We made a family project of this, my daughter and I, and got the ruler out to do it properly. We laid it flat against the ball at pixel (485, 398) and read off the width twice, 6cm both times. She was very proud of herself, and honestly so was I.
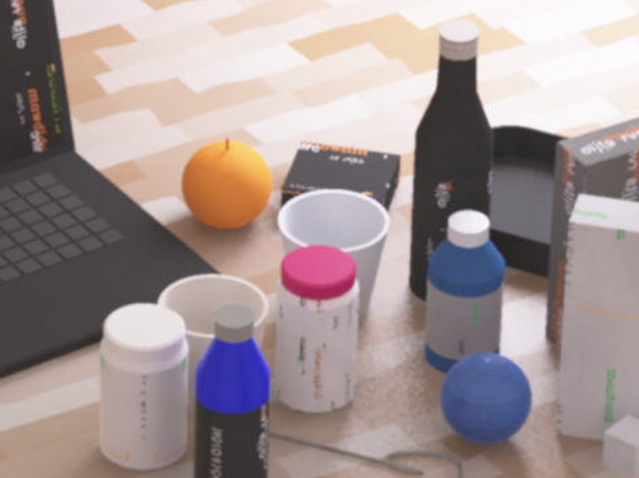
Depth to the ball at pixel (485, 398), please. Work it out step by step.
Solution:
Physical size ~ 6.0 cm, as given
Edges: (441, 398), (531, 398)
Size in pixels = 531 - 441 = 90 px
Focal length ~ 5640 px
Distance = focal length * physical size / size in pixels = 5640 * 6.0 / 90 = 376.0 cm
